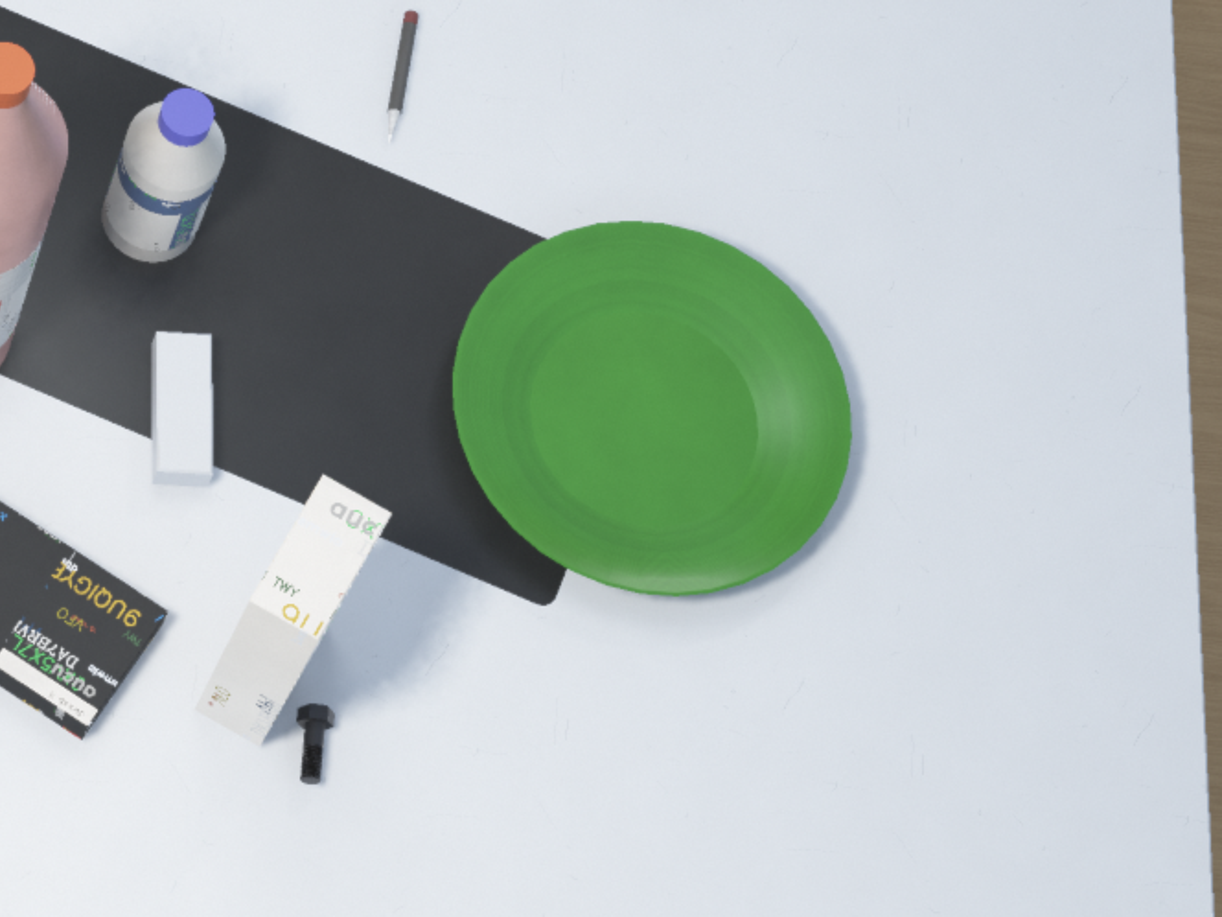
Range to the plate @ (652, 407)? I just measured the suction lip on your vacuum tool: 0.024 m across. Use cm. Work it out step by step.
True size ≈ 23.7 cm
Edge pixels: (478, 303), (826, 513)
Size in the image = √((826 − 478)² + (513 − 303)²) = 406 px
Focal length ≈ 4230 px
Depth = focal length × true size ÷ size in the image = 4230 × 23.7 ÷ 406 = 246.9 cm
